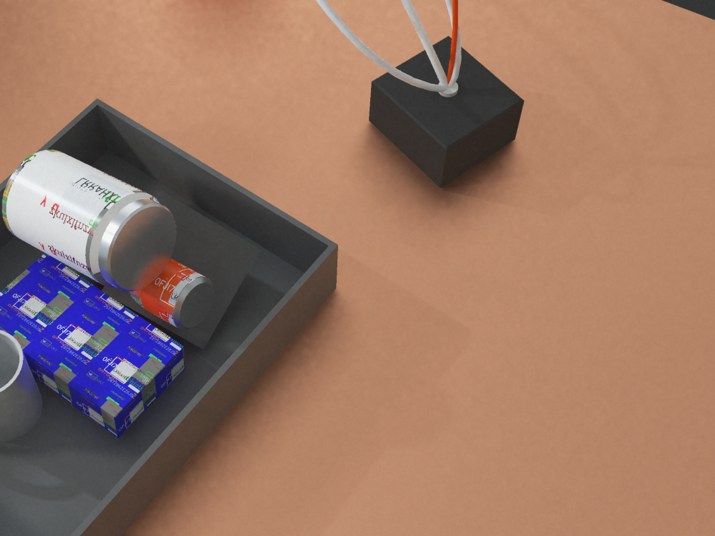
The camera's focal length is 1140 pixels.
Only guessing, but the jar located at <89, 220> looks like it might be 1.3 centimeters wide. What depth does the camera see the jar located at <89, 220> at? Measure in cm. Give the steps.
Physical size ≈ 8.6 cm
Endpoints: (67, 264), (110, 175)
Apparent size = √((110 - 67)² + (264 - 175)²) = 99 px
Distance = focal length × physical size / apparent size = 1140 × 8.6 / 99 = 99.0 cm
